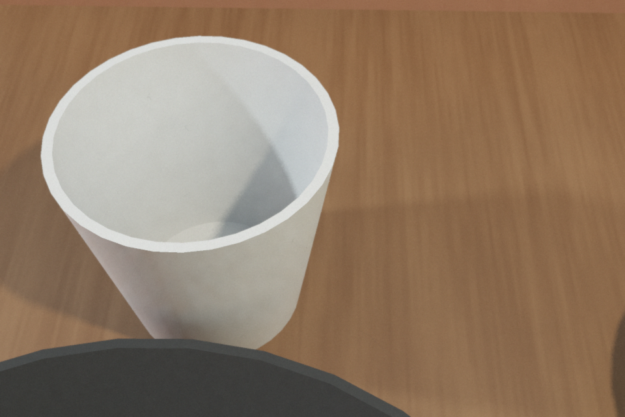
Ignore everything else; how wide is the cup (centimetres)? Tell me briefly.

Edge to edge, the cup spans 8.1cm.

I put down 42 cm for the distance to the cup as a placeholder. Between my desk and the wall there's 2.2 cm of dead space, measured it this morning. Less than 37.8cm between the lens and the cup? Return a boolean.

True

